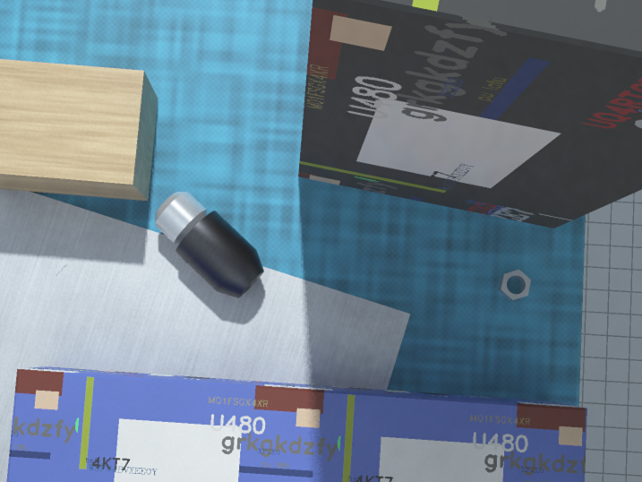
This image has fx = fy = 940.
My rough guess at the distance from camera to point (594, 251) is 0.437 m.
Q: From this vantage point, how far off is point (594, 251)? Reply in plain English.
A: Roughly 1.209 m from the viewpoint.
